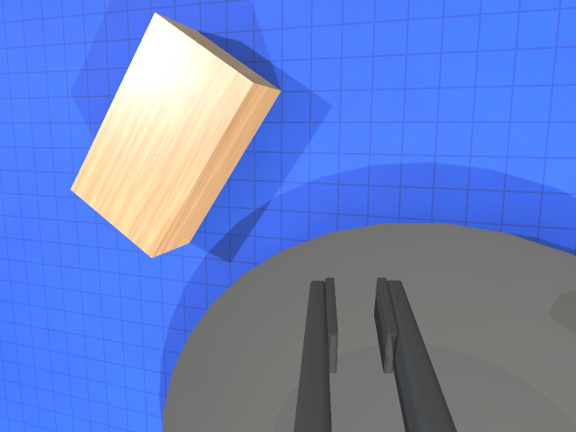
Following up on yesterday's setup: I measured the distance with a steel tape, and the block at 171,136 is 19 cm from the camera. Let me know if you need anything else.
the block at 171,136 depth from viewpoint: 19 cm
